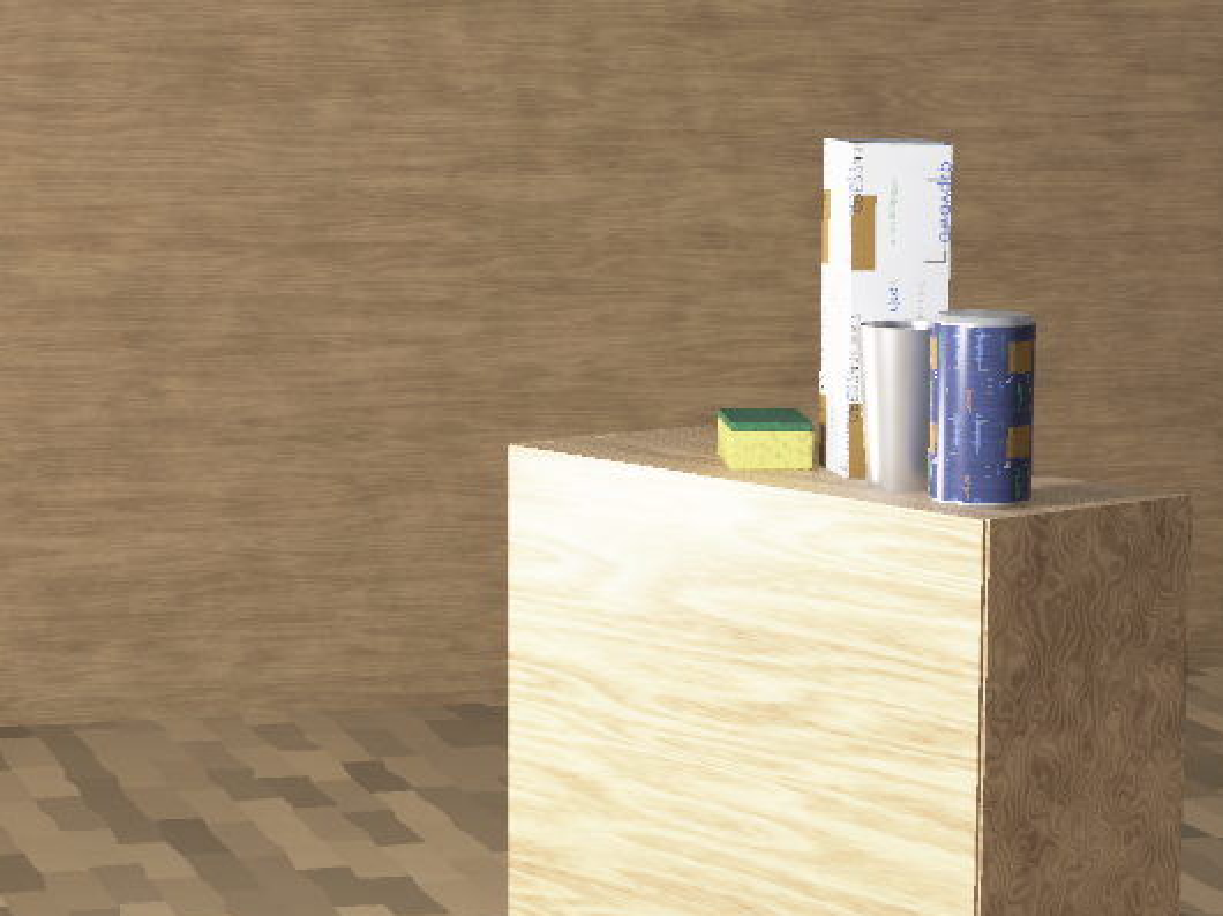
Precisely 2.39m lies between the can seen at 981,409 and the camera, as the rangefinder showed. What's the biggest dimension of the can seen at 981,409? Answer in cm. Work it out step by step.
Distance ~ 239.0 cm (your figure)
Edges: (980, 509), (984, 310)
Size in the image = sqrt((984 - 980)**2 + (509 - 310)**2) = 199 px
Focal length ~ 3970 px
True size = distance * size in the image / focal length = 239.0 * 199 / 3970 = 12.0 cm
